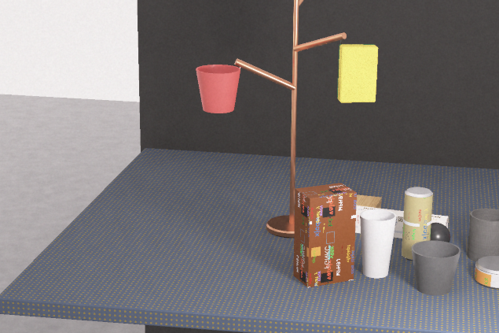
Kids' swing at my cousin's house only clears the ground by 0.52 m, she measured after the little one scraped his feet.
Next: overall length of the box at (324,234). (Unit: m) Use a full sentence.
The longest visible dimension of the box at (324,234) is 0.18 m.
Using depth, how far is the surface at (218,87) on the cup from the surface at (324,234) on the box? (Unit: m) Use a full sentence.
The straight-line distance between the surface at (218,87) on the cup and the surface at (324,234) on the box is 0.36 m.
